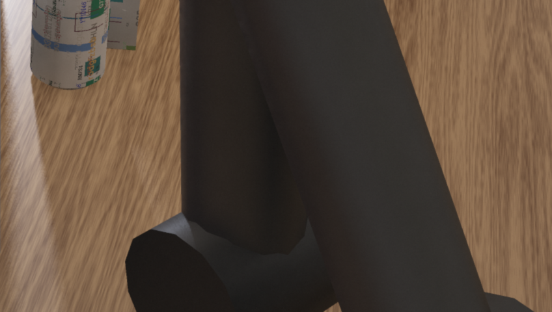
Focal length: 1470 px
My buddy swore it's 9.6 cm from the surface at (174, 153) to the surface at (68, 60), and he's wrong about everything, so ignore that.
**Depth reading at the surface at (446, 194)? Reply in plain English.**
Approximately 82.8 cm.

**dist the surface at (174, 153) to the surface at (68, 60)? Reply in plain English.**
It's about 12.3 cm.

